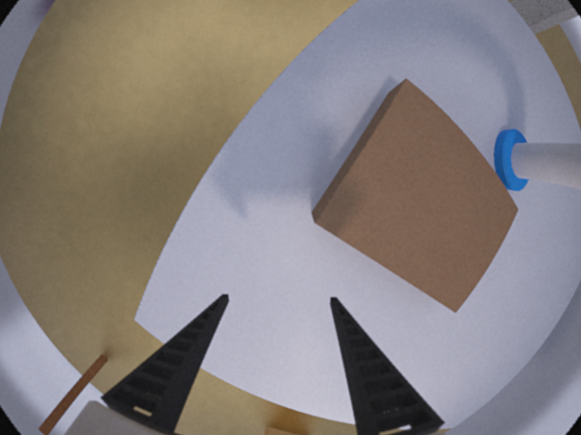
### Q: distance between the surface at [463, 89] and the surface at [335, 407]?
56.1 cm or so.

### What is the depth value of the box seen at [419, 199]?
It's about 16.9 cm away.

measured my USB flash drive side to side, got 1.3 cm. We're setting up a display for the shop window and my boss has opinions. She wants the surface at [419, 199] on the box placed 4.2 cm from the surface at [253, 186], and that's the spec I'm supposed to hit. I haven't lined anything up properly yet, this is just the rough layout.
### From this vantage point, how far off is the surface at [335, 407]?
The surface at [335, 407] sits about 30 cm away.

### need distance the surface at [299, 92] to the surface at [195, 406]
They're about 251.7 cm apart.

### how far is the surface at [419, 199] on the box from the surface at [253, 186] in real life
~16 cm

